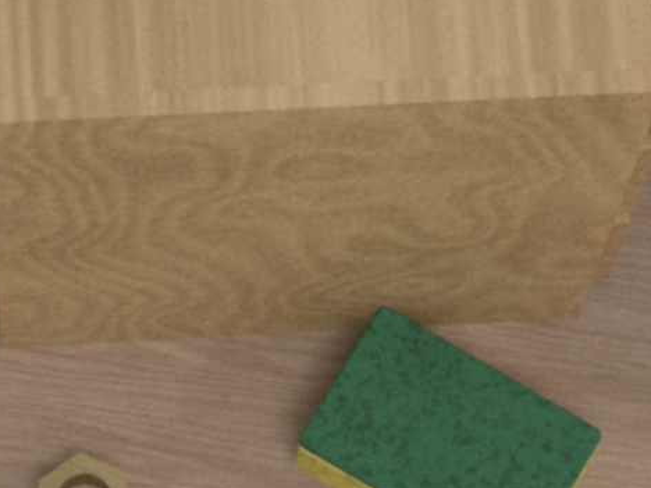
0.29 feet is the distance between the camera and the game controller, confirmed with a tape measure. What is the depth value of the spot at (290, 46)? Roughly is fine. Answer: 4 feet
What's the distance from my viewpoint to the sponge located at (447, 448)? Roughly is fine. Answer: 5 feet
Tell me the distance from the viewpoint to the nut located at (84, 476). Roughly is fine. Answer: 5 feet
